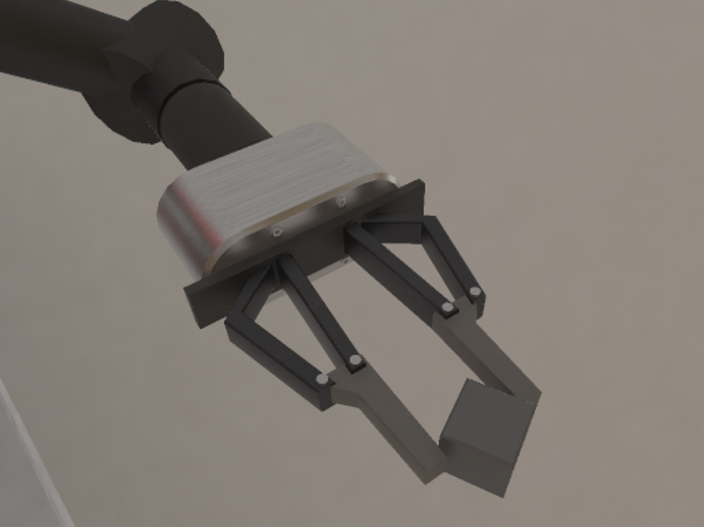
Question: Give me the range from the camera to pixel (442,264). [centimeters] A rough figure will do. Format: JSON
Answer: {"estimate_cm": 28}

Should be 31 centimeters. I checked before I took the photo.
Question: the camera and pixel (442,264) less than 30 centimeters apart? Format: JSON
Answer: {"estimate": false}

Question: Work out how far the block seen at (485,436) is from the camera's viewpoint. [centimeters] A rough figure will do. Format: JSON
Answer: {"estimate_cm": 23}

